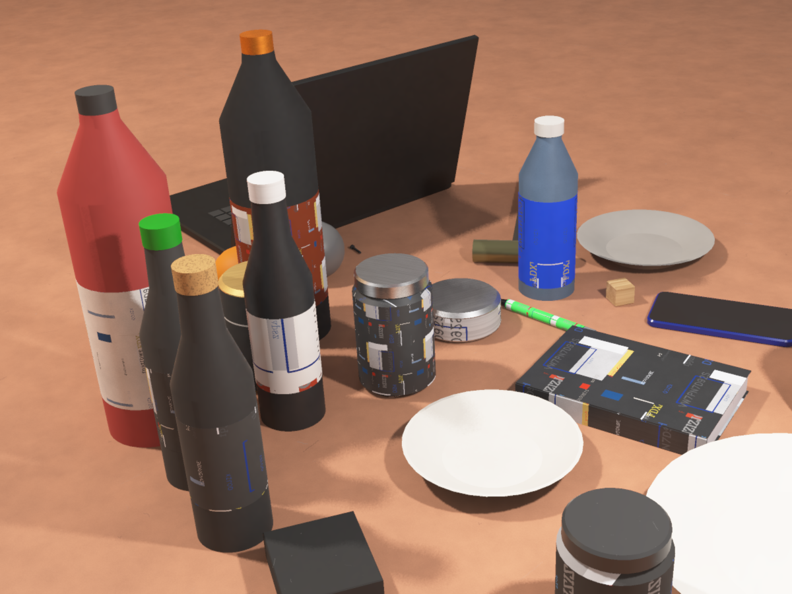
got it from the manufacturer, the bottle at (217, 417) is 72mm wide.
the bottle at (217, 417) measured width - 72mm
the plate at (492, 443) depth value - 1097mm
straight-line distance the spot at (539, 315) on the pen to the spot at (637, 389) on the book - 224mm
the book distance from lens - 1130mm
